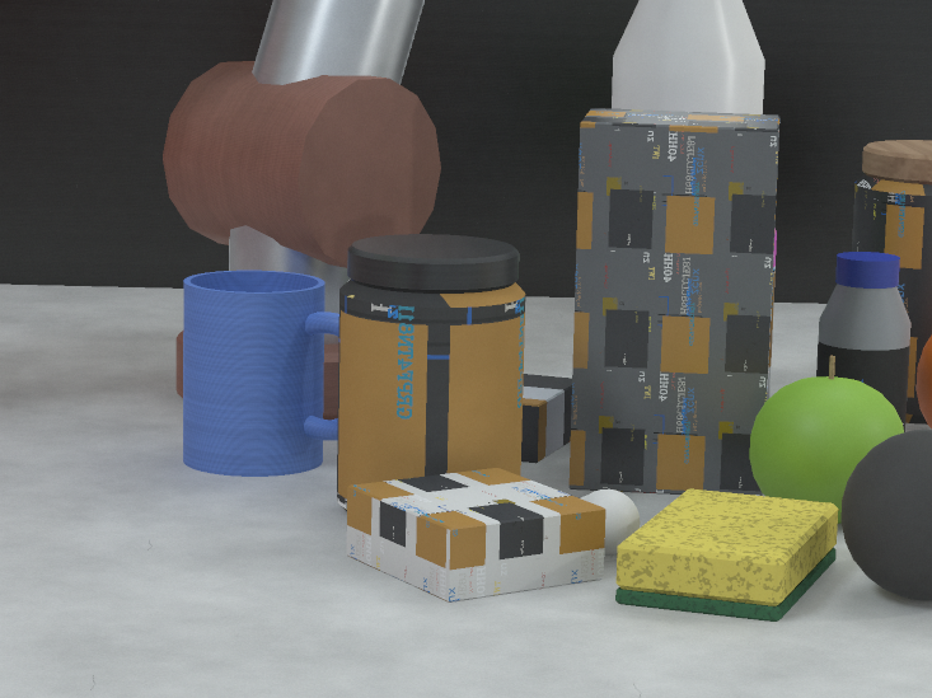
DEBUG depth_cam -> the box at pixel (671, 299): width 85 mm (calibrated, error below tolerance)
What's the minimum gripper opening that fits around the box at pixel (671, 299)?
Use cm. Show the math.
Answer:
True size ≈ 8.5 cm (given)
So the width is 8.5 cm.
